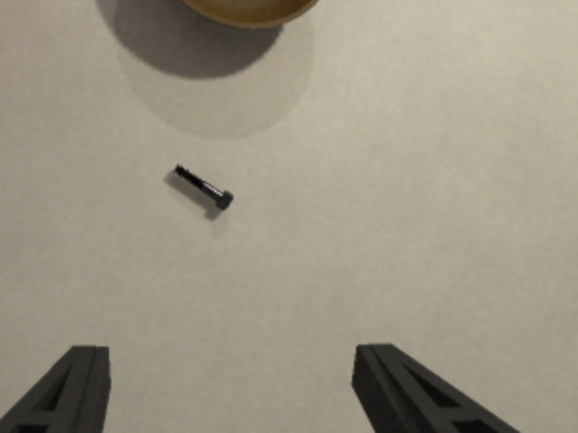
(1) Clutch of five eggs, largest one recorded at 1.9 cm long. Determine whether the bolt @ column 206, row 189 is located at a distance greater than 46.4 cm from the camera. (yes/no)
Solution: no
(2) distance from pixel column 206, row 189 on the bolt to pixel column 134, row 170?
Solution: around 3.9 cm
